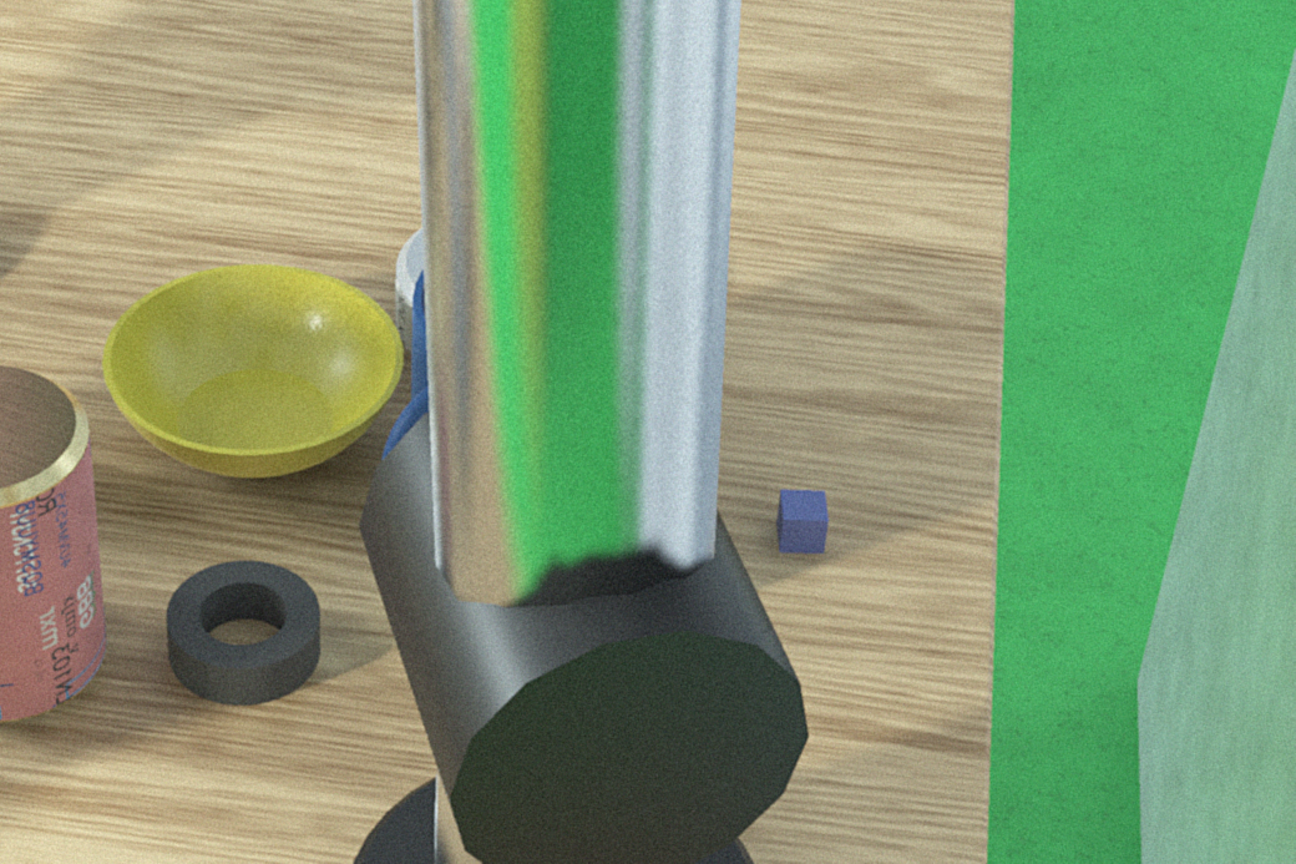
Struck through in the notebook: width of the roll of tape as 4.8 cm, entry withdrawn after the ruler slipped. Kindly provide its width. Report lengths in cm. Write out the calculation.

Distance from the camera ≈ 100.9 cm
Edge pixels: (167, 632), (319, 632)
Size in pixels = 319 − 167 = 152 px
Focal length ≈ 2810 px
Real size = distance from the camera × size in pixels ÷ focal length = 100.9 × 152 ÷ 2810 = 5.5 cm
